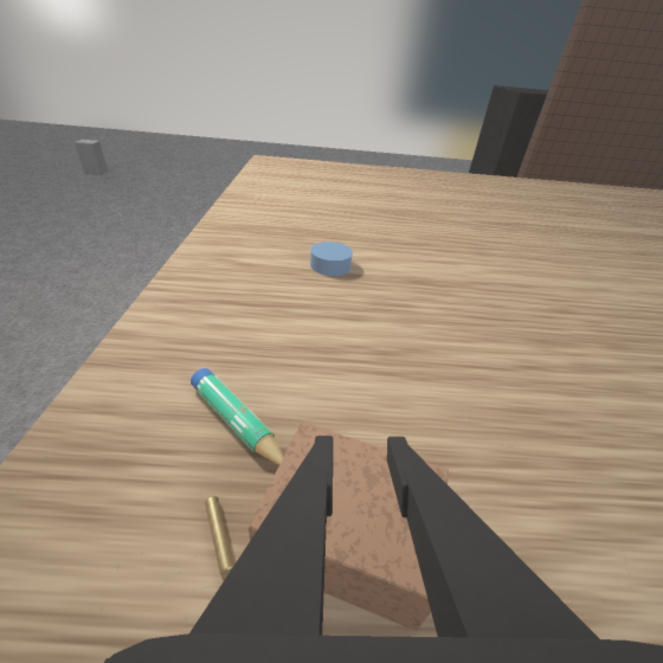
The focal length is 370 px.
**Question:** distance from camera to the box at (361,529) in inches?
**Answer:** 7.2 inches

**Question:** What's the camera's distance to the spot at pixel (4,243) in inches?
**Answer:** 75 inches

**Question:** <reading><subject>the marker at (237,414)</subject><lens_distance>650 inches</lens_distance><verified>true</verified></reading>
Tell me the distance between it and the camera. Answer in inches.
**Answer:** It looks closer to 10.5 inches, so I'd double-check that 650 inches.

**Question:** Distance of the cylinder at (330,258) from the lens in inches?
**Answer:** 18.2 inches

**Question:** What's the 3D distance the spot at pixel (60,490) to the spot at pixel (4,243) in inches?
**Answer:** 92 inches

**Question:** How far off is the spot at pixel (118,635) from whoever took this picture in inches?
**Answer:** 7 inches

